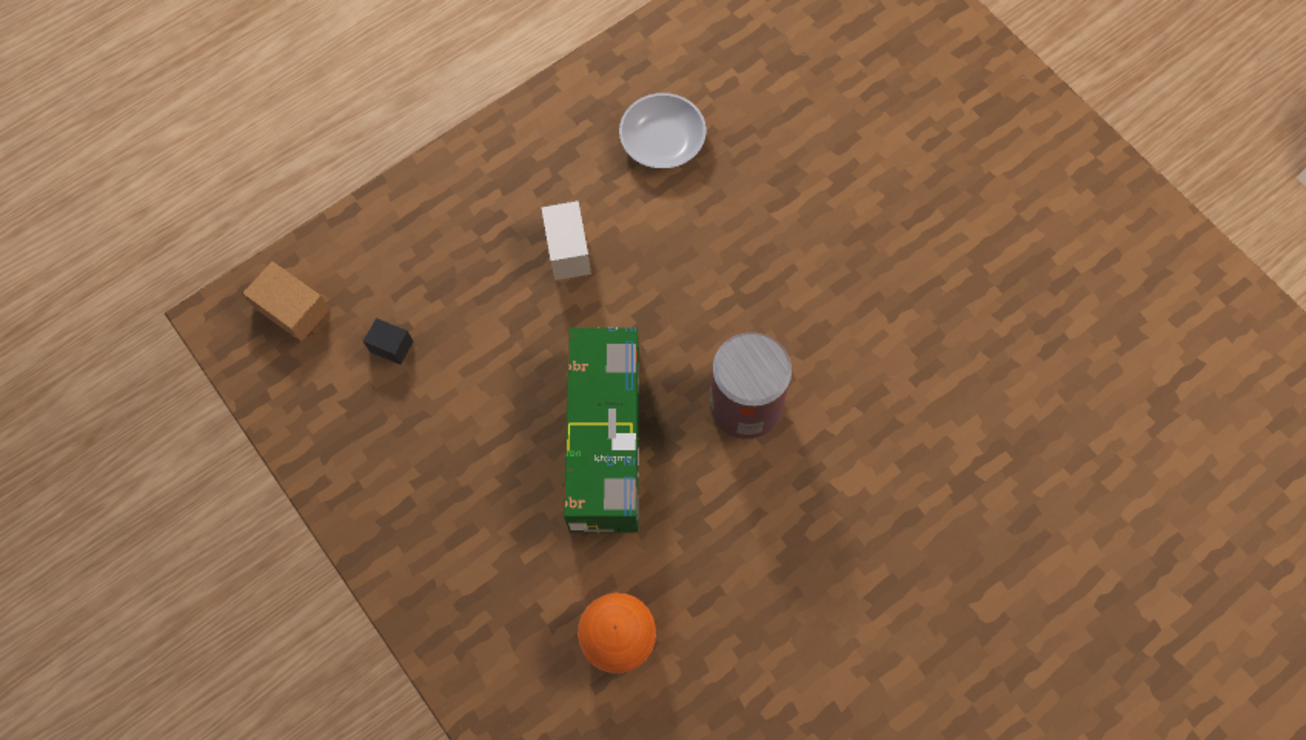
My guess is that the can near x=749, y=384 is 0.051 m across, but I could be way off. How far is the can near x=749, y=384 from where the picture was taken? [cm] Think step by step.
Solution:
Actual size ≈ 6.8 cm
Edges: (712, 380), (786, 390)
Size in the image = sqrt((786 - 712)^2 + (390 - 380)^2) = 75 px
Focal length ≈ 1200 px
Depth = focal length * actual size / size in the image = 1200 * 6.8 / 75 = 108.8 cm
